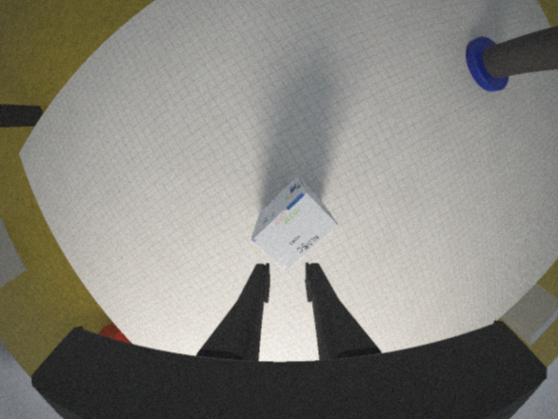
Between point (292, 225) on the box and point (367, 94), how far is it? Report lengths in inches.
7.5 in
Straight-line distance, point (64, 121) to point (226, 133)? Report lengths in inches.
11.3 in
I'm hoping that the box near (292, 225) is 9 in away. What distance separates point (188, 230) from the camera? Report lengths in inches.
12.4 in
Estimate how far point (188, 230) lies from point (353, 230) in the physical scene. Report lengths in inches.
8.6 in
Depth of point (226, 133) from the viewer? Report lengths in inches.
11.1 in
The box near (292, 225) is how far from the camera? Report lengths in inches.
8.4 in
